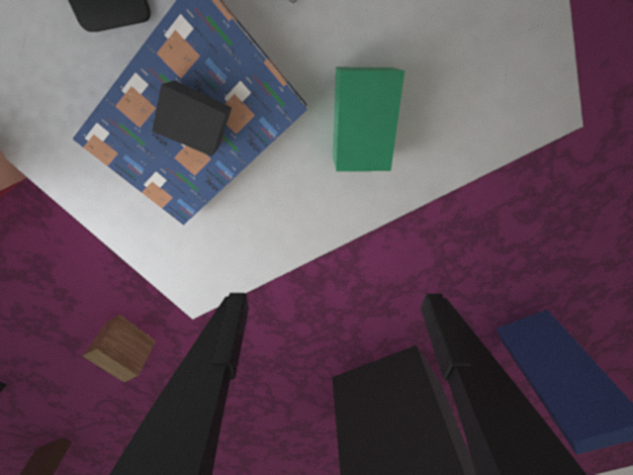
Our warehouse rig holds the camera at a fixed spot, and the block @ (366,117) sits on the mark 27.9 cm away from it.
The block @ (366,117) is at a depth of 27.9 cm.
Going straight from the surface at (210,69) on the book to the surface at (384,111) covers 15.5 cm.
